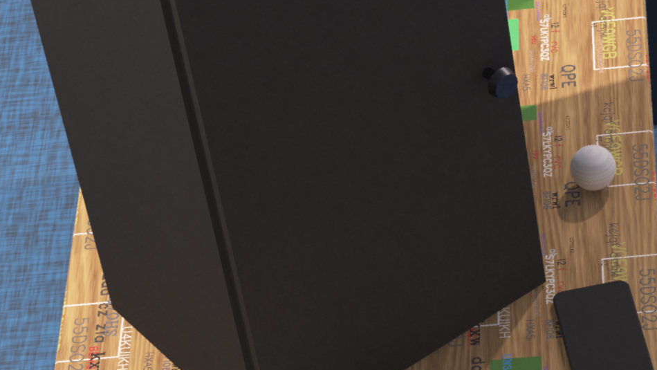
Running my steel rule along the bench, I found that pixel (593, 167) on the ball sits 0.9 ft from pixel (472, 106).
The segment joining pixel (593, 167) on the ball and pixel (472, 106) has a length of 0.9 ft.
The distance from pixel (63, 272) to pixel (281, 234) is 5.2 ft.
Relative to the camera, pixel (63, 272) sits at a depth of 14.3 ft.
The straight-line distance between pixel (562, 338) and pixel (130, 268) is 1.3 ft.
